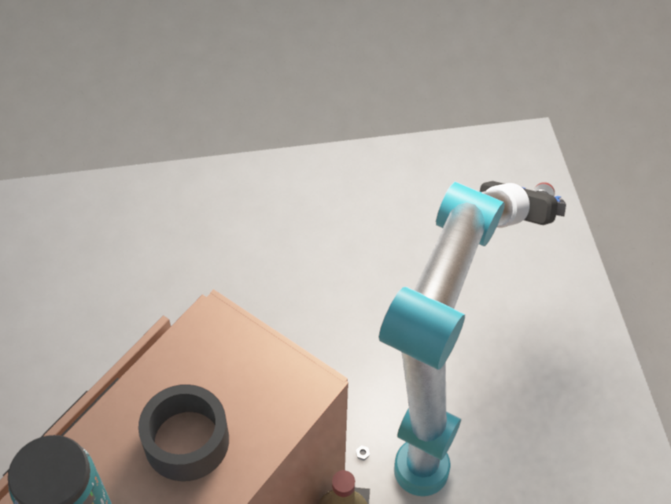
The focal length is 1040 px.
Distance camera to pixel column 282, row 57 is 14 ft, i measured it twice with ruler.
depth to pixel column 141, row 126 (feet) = 13
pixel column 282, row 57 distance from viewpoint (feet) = 14
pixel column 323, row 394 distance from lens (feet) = 5
